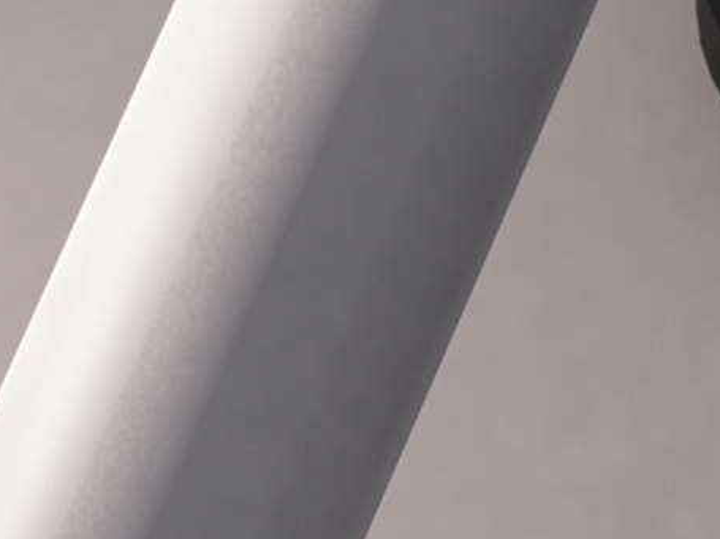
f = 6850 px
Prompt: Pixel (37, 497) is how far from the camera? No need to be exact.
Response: 98 centimetres.

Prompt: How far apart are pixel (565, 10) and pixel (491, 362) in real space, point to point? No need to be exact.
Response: 43 centimetres.

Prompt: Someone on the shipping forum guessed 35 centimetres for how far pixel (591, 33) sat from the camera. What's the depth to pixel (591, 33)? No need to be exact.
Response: 148 centimetres.

